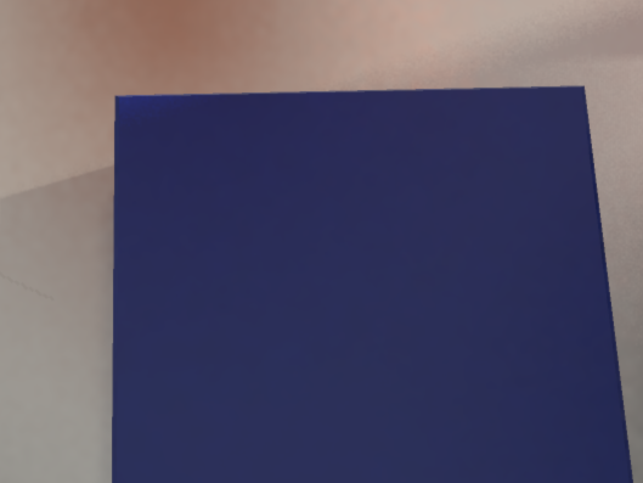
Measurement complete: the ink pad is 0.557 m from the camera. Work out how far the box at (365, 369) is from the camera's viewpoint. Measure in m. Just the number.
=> 0.286
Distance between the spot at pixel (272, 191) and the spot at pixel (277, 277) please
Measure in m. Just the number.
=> 0.016
